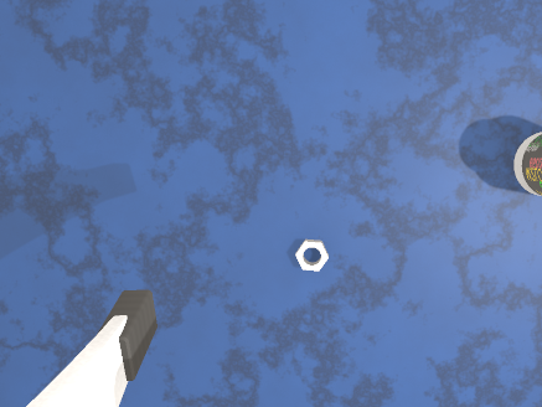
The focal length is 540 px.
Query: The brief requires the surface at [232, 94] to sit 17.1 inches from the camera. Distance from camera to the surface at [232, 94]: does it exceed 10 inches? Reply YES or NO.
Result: YES.
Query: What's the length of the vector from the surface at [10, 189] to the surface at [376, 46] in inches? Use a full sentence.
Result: The 3D distance between the surface at [10, 189] and the surface at [376, 46] comes to 10.4 inches.
